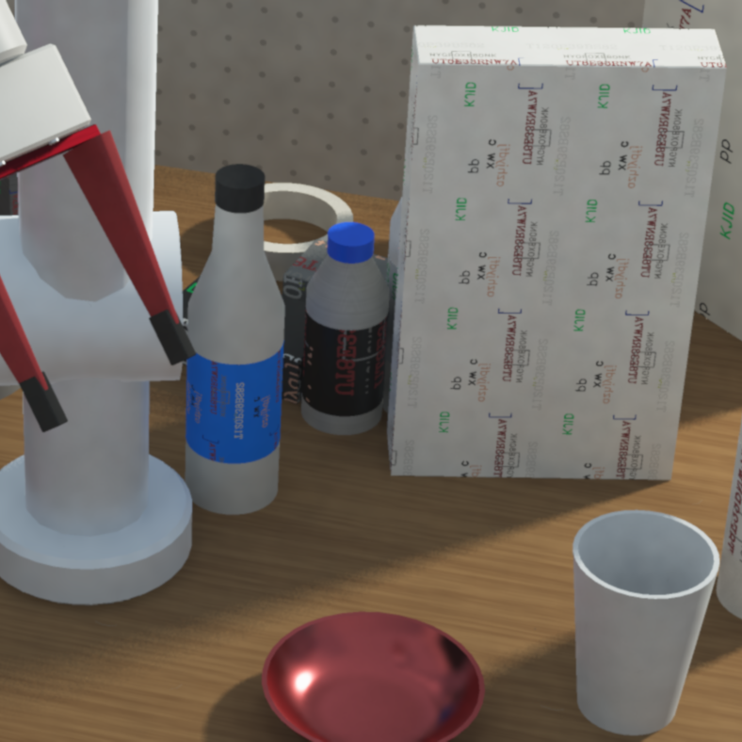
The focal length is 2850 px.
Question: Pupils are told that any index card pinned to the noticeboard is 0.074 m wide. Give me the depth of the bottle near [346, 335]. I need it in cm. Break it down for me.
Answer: Real size ≈ 14.6 cm
Edge pixels: (340, 434), (351, 222)
Size in the image = √((351 - 340)² + (434 - 222)²) = 212 px
Depth = focal length × real size / size in the image = 2850 × 14.6 / 212 = 196.3 cm
